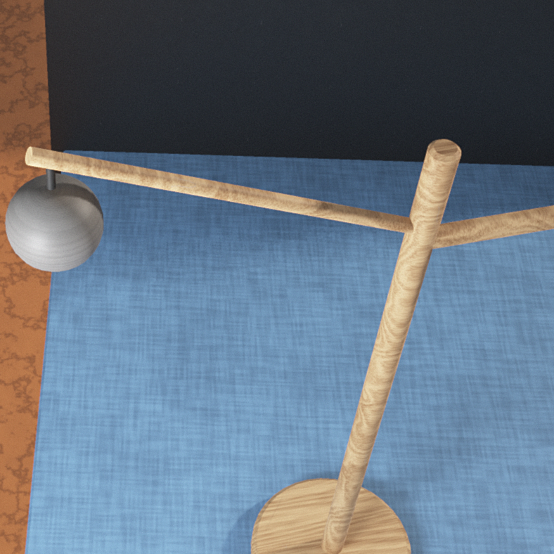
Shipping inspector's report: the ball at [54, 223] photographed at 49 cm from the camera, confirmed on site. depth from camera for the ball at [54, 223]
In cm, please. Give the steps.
Distance from the camera = 49.0 cm (as stated)
So the depth is 49.0 cm.
